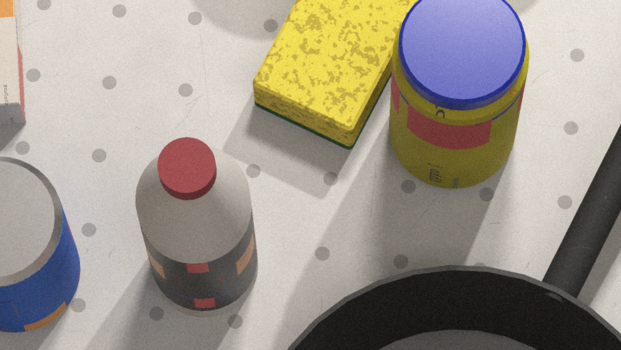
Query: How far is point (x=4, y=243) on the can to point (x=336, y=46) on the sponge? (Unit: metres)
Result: 0.24
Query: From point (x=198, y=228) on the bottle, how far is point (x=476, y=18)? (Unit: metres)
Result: 0.19
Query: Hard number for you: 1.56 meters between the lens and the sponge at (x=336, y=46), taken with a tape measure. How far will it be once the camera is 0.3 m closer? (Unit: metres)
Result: 1.26
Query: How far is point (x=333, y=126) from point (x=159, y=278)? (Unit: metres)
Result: 0.14
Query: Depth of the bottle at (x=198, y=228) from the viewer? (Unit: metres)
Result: 1.41
